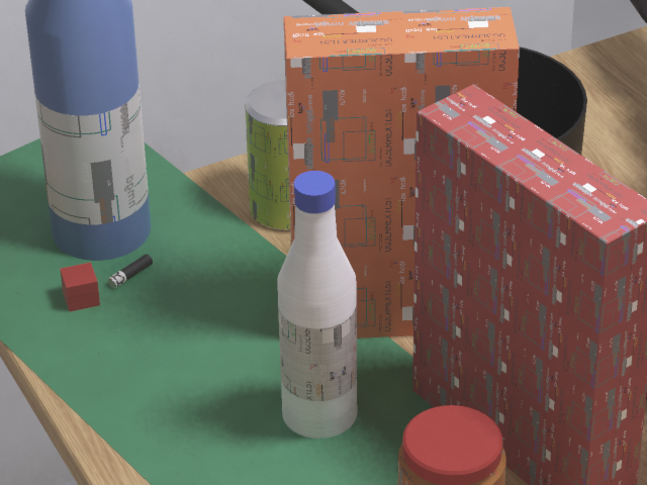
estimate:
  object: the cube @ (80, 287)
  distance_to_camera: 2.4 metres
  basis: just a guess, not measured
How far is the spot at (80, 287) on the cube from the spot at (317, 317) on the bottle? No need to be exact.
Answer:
Straight line: 0.3 metres.
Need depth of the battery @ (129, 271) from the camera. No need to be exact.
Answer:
It's 1.9 metres away.
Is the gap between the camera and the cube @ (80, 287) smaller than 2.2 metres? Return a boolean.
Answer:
true
